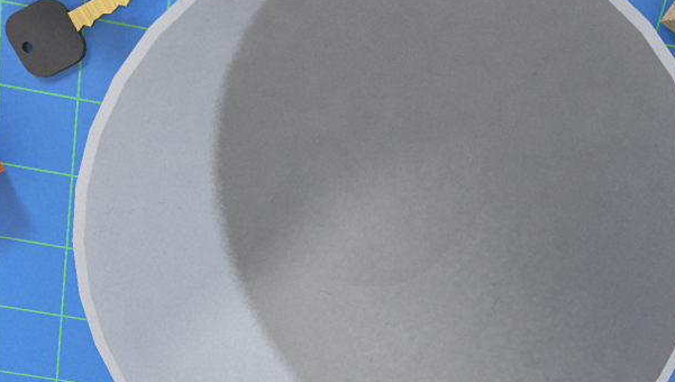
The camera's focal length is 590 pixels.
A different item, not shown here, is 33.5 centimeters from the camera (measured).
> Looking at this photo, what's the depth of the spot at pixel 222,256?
22.4 centimeters
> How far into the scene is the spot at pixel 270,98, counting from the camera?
21.6 centimeters
